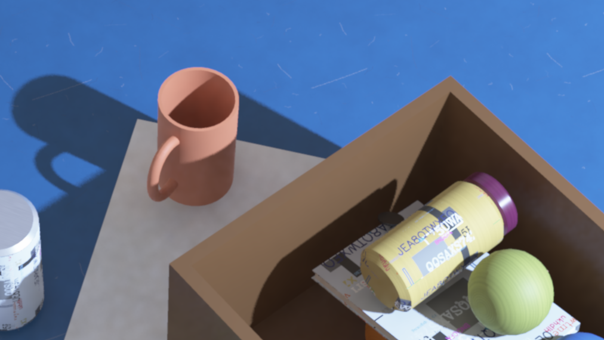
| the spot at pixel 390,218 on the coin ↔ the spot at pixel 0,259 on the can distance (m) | 0.33 |
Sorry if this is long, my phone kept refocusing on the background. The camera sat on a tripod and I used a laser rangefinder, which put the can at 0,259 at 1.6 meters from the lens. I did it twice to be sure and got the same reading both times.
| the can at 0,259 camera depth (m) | 1.6 |
